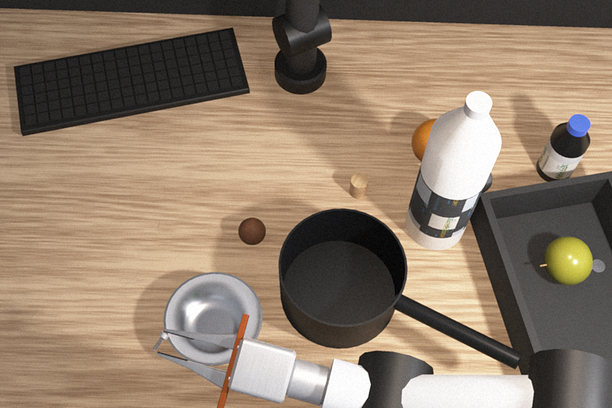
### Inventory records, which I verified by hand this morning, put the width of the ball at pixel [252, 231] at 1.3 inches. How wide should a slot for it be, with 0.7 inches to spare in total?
2 inches

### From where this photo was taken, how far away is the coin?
around 40.3 inches

